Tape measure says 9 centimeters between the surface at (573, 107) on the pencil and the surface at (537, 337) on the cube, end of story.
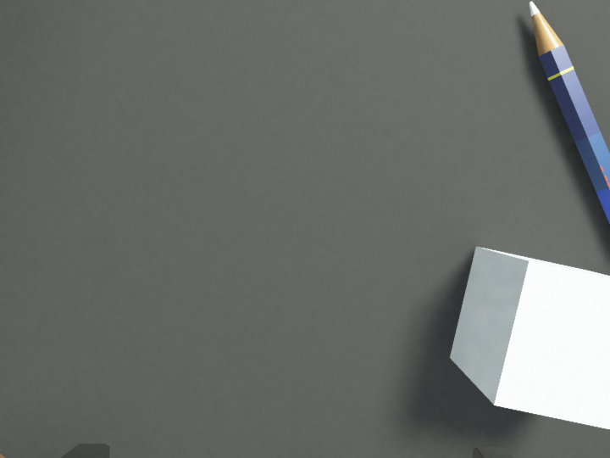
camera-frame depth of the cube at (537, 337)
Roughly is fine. about 15 centimeters
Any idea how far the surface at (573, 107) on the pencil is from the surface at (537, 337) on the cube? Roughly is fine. 9 centimeters
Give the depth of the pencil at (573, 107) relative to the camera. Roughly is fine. about 19 centimeters
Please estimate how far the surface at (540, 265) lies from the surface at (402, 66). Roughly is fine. about 9 centimeters
